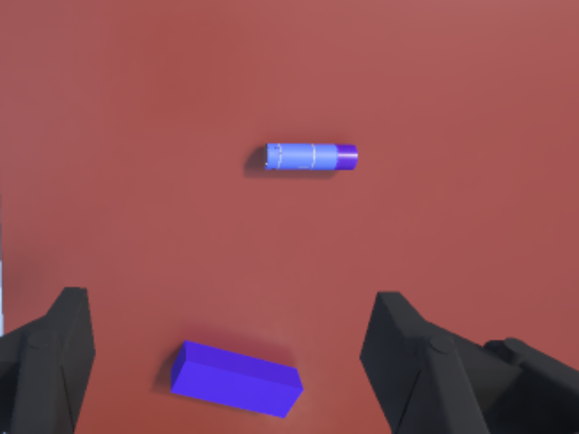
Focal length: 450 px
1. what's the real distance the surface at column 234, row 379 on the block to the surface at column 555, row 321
About 23.7cm
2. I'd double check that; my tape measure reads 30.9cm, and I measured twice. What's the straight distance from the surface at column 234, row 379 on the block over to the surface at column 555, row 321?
30.9cm
